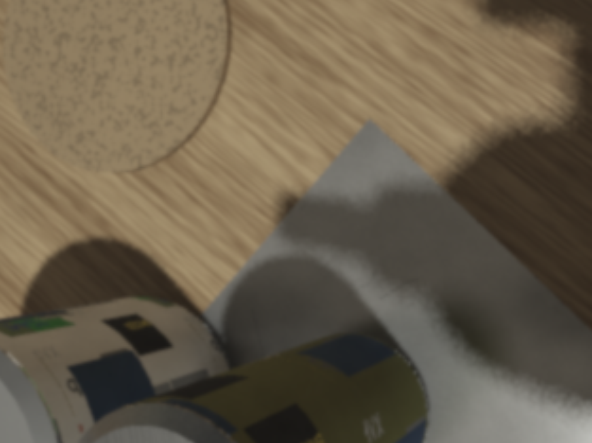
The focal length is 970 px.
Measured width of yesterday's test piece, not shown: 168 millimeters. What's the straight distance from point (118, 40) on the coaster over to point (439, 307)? Close to 154 millimeters.
